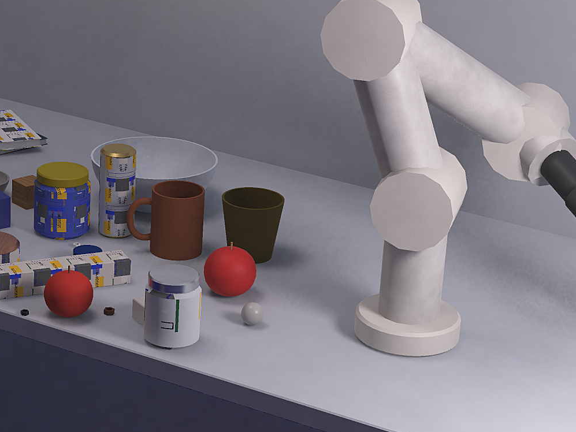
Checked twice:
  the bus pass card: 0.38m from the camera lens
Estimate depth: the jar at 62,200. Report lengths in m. 2.63m
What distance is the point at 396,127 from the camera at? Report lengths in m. 2.28m
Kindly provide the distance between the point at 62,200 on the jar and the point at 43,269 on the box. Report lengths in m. 0.19m
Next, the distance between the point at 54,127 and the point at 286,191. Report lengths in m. 0.48m
